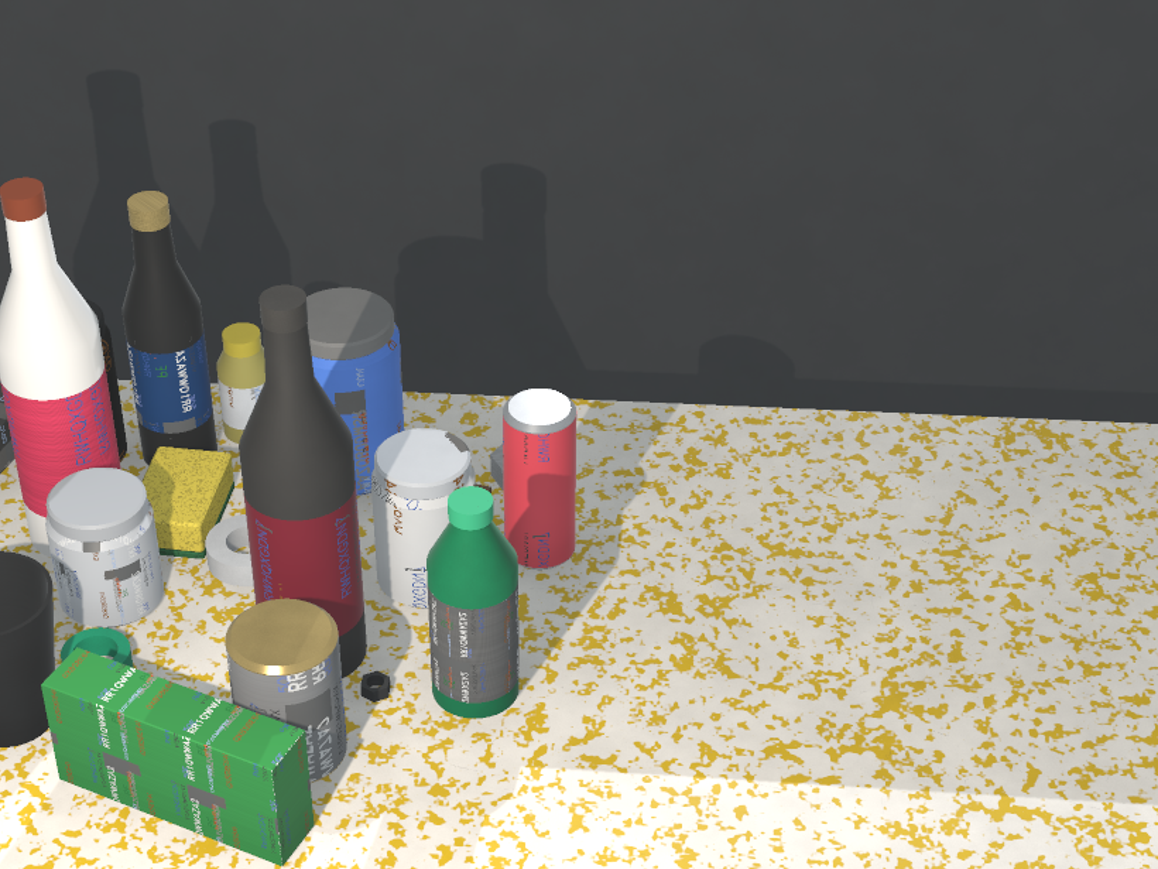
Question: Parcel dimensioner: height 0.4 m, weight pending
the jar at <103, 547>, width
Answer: 0.08 m

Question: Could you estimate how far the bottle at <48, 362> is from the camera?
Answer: 1.59 m

